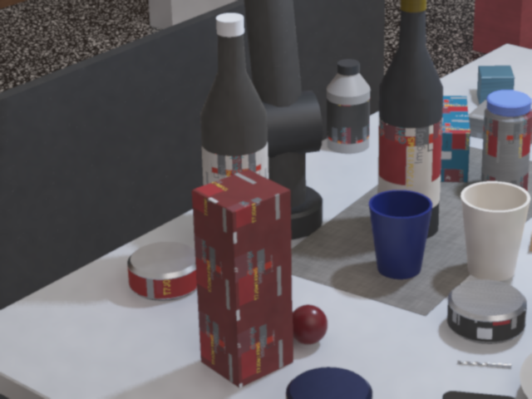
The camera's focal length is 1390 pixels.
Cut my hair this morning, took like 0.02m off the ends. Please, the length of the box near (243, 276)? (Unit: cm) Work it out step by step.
Distance ≈ 141.7 cm
Edges: (240, 172), (251, 382)
Apparent size = √((251 − 240)² + (382 − 172)²) = 210 px
True size = distance × apparent size / focal length = 141.7 × 210 / 1390 = 21.4 cm
